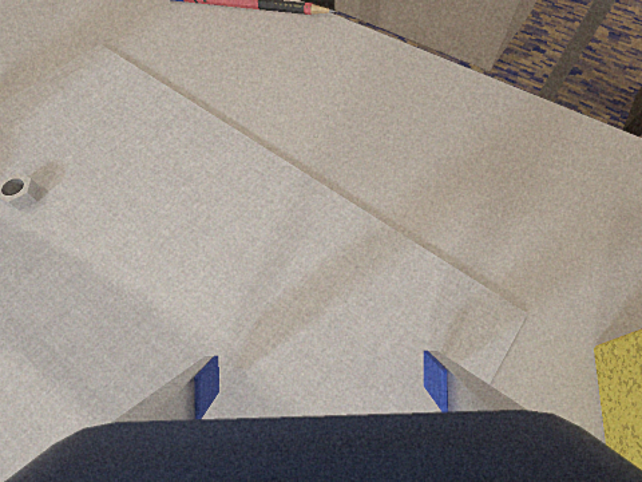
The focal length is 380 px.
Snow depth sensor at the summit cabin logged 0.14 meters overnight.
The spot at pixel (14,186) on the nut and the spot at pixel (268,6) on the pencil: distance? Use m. 0.2 meters
